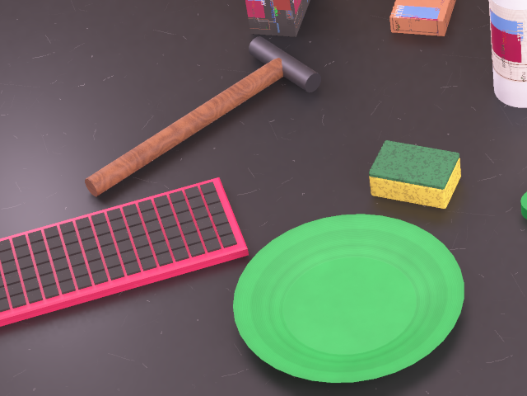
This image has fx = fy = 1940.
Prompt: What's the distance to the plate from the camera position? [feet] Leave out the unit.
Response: 7.1

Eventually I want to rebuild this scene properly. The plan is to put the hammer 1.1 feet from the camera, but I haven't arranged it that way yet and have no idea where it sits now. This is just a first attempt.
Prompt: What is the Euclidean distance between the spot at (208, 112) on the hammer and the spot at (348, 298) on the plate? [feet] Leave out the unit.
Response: 1.2

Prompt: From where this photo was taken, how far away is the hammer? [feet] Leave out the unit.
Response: 7.8

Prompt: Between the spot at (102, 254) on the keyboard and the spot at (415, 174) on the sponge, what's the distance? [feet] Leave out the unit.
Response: 1.2

